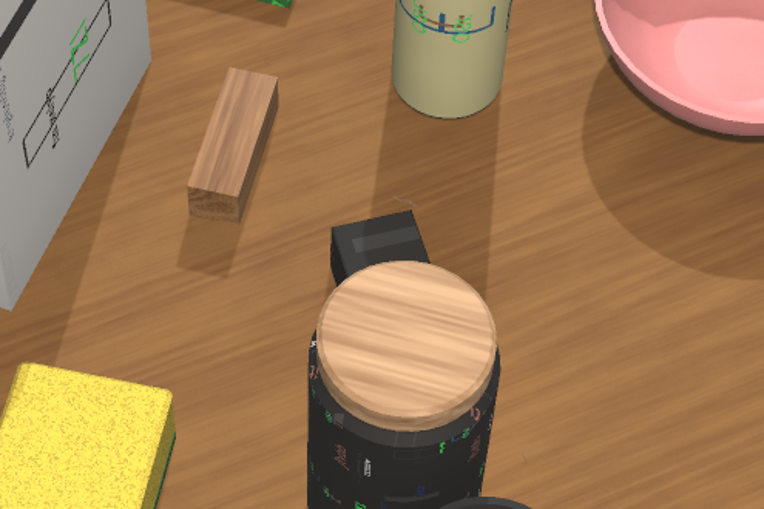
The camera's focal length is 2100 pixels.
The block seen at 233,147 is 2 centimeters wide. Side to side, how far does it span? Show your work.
Real size ≈ 2.0 cm (from the question)
Answer: 2.0 cm
